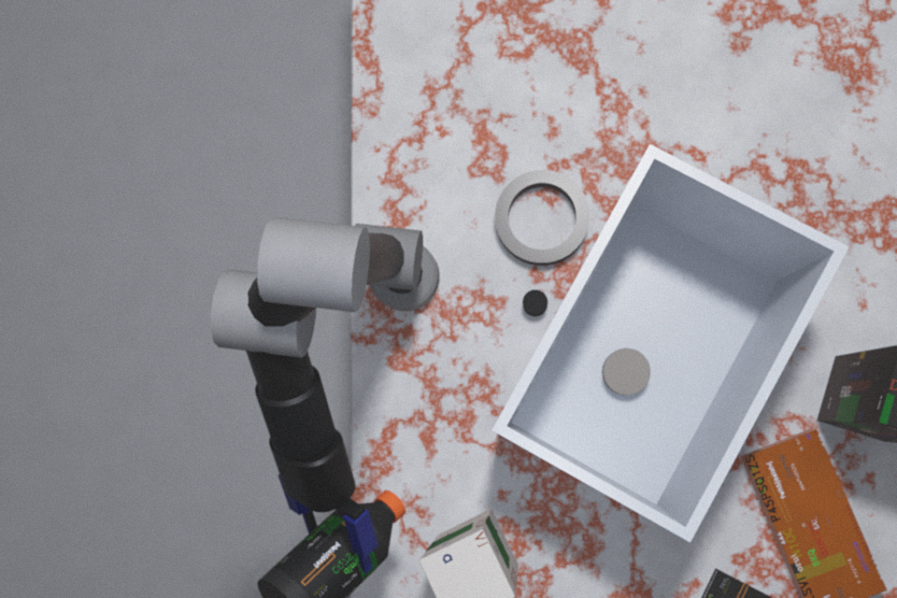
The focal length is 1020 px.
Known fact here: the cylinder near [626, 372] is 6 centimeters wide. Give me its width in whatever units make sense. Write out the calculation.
True size ≈ 6.0 cm (your figure)
So the width is 6.0 cm.
